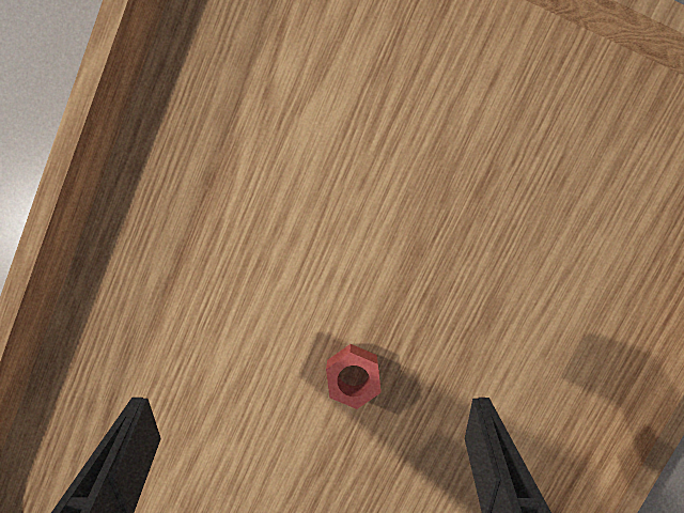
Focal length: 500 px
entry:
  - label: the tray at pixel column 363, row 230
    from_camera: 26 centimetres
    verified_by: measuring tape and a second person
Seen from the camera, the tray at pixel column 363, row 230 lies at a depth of 26 centimetres.
